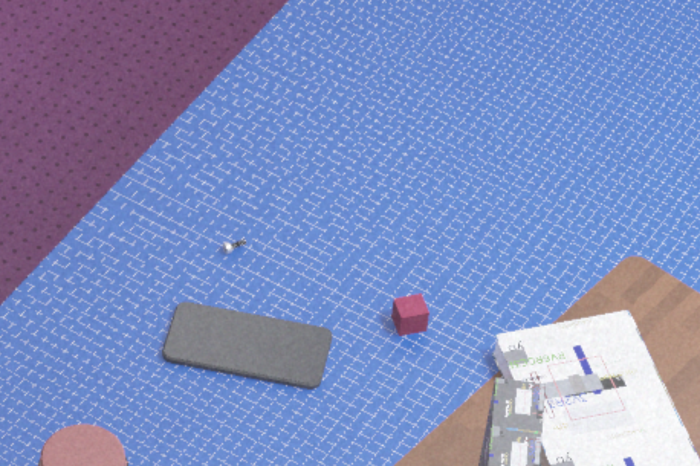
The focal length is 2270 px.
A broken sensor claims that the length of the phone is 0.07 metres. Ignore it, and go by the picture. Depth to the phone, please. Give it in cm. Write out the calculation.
Real size ≈ 15.2 cm
Edges: (169, 330), (325, 360)
Apparent size = √((325 − 169)² + (360 − 330)²) = 159 px
Depth = focal length × real size / apparent size = 2270 × 15.2 / 159 = 217.0 cm
